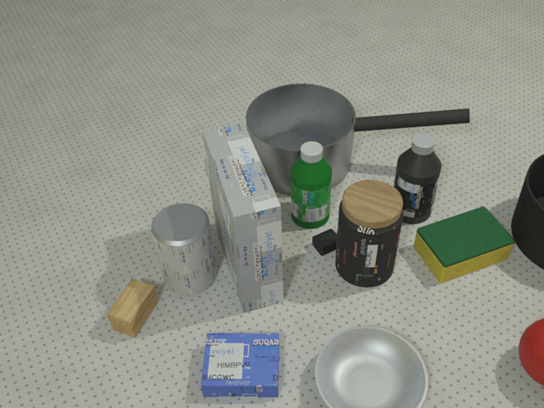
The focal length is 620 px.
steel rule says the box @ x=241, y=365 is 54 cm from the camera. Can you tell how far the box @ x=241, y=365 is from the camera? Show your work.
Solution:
Depth ≈ 54.0 cm (as stated)
There's nothing to calculate: the depth is 54.0 cm.
